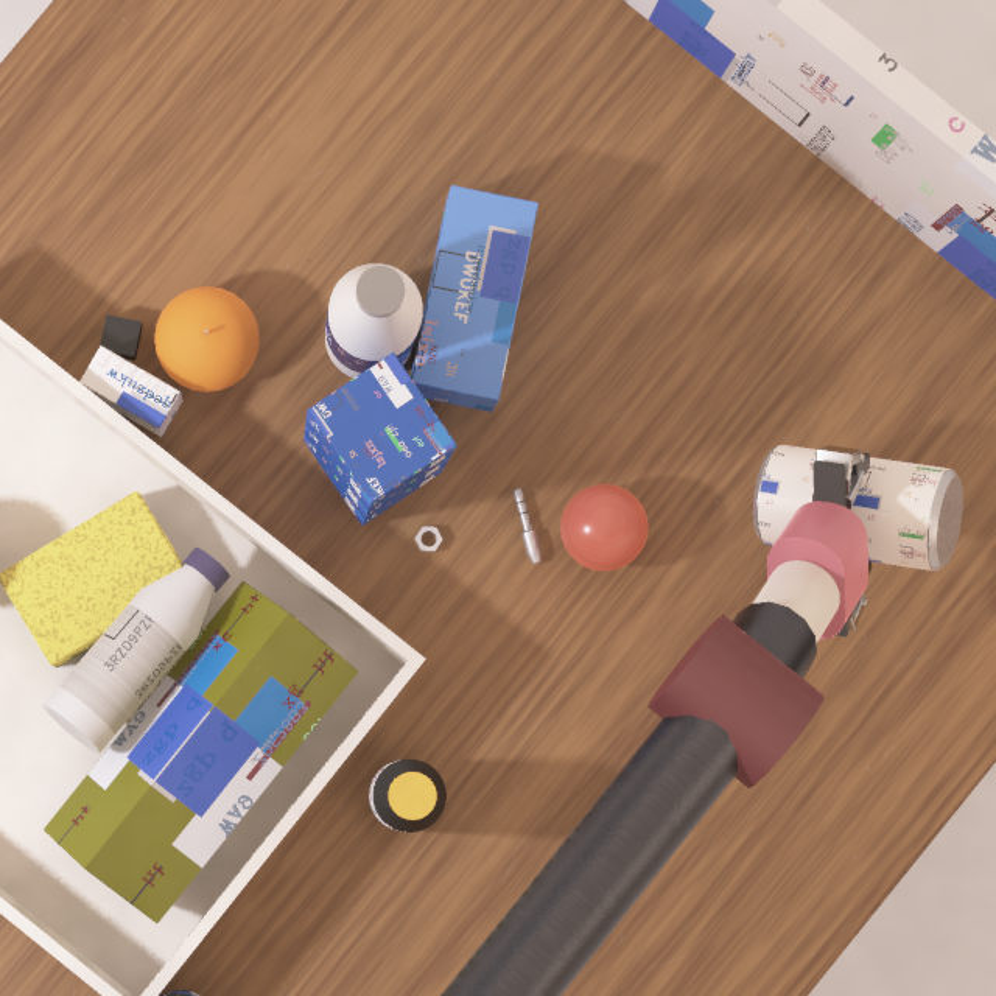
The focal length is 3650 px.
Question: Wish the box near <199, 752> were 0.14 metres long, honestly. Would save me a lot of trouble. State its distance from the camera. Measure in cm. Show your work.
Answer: True size ~ 20.8 cm
Endpoints: (99, 878), (302, 624)
Apparent size = sqrt((302 - 99)**2 + (878 - 624)**2) = 325 px
Distance = focal length * true size / apparent size = 3650 * 20.8 / 325 = 233.6 cm
